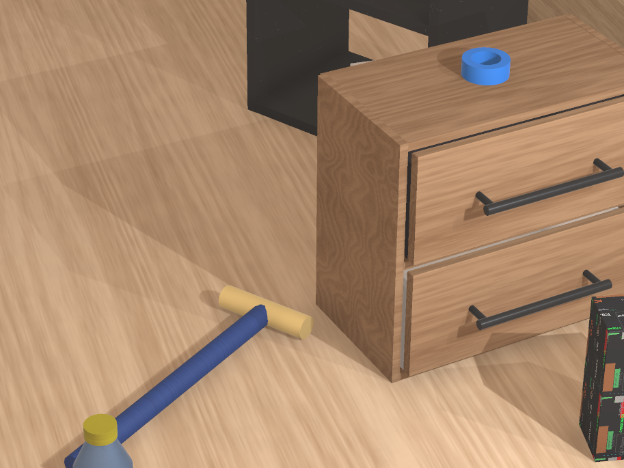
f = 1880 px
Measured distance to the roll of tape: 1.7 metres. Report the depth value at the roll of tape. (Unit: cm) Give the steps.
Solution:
Distance from the camera = 170.0 cm (given)
No estimate is needed, so the answer is 170.0 cm.
